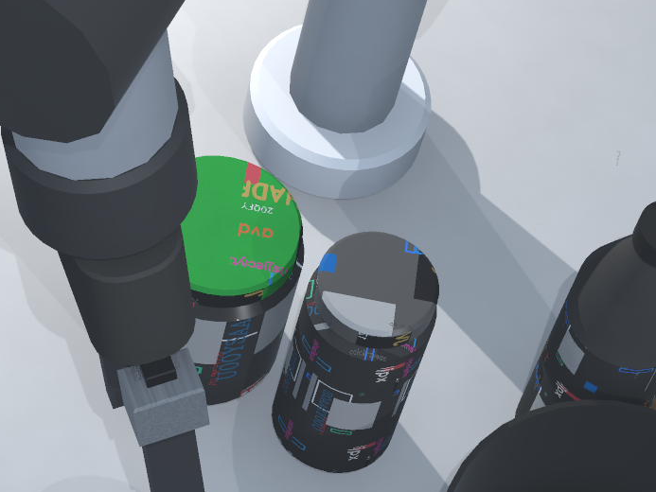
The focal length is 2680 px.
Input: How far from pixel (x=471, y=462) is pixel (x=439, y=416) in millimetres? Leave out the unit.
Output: 121
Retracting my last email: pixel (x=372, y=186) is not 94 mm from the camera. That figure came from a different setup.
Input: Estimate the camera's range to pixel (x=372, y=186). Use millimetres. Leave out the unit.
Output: 1417
